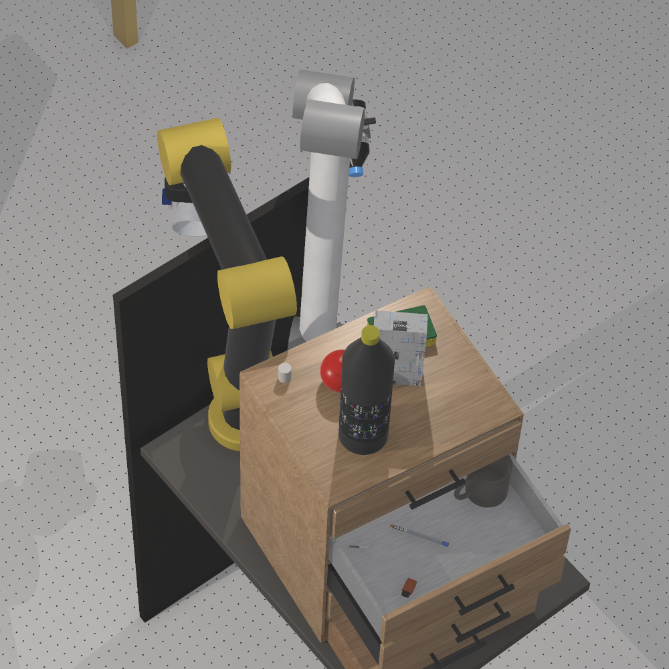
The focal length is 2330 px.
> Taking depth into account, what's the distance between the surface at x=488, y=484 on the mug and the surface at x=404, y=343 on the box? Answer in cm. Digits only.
32
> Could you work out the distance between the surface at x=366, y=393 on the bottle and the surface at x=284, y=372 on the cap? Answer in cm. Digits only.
26
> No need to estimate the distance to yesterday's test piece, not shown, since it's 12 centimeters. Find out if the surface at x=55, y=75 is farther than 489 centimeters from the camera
yes
